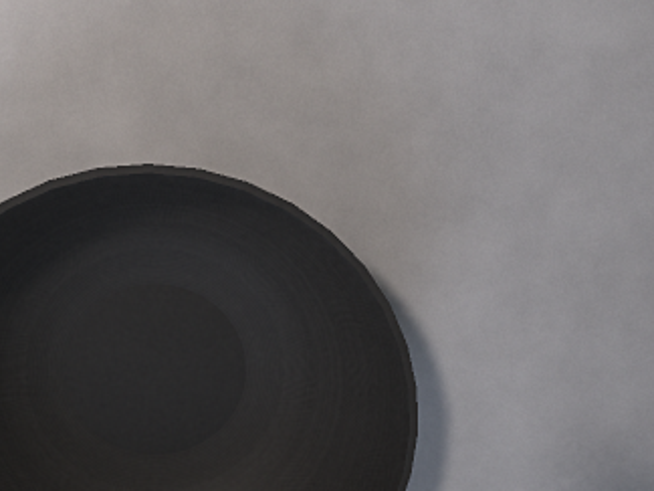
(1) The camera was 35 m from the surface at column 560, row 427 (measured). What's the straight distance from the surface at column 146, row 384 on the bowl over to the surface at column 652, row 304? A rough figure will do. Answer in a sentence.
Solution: My estimate is 22 cm.
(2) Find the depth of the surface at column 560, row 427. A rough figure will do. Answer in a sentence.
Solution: 35 m can't be right. It looks like about 35 cm.
